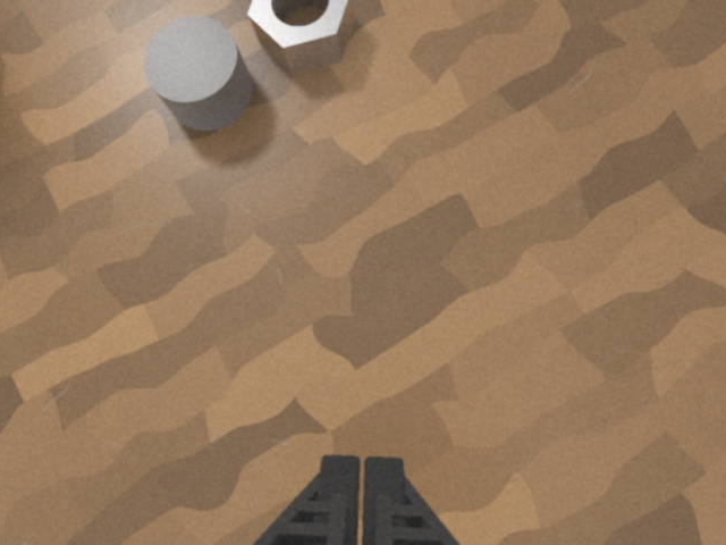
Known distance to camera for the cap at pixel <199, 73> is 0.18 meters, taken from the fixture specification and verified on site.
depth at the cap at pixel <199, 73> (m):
0.18
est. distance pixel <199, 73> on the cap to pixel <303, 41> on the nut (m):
0.03
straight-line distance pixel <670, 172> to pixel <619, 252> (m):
0.03
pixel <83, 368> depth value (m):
0.18
